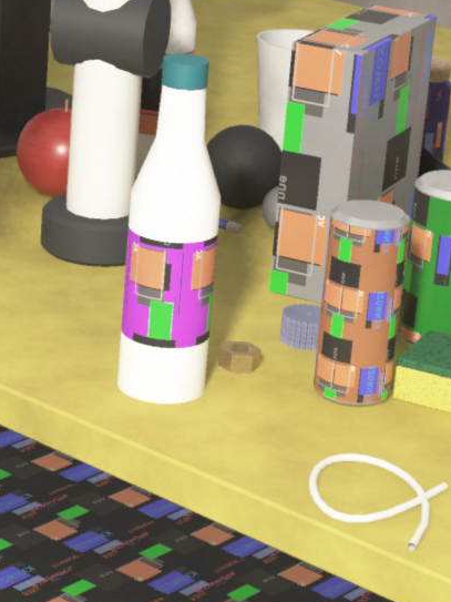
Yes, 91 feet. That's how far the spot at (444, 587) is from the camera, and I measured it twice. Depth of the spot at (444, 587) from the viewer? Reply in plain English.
I think there's been a mix-up: it looks like 4 feet, not 91 feet.
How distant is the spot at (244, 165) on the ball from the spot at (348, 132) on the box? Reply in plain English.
Somewhere around 0.7 feet.
